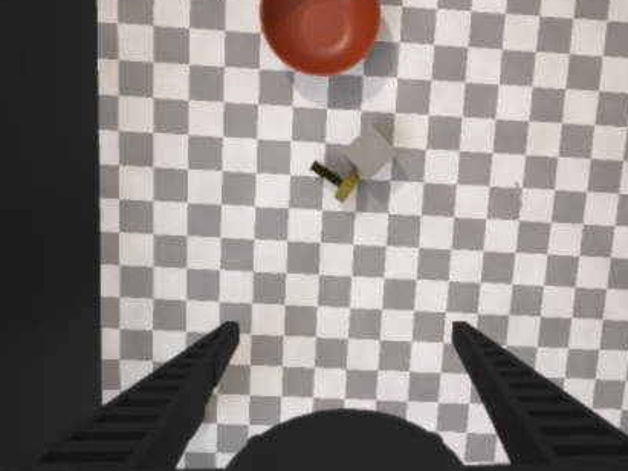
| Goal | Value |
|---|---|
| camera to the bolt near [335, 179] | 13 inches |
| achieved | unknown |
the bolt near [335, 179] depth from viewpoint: 18.6 inches
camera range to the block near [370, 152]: 17.5 inches
